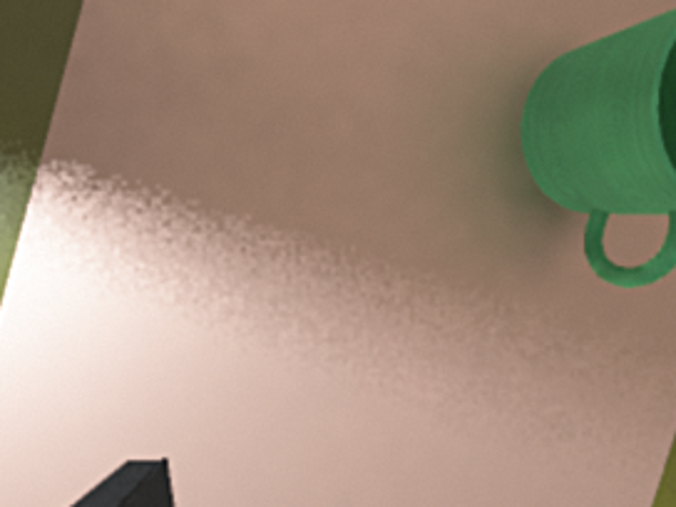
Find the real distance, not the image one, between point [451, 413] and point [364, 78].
18.2 cm or so.
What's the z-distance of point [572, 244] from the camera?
It's about 37.5 cm away.
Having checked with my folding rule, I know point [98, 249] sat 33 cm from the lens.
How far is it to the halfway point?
Going by the figure you gave, it's 16.5 cm.
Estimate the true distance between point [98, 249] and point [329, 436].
14.4 cm
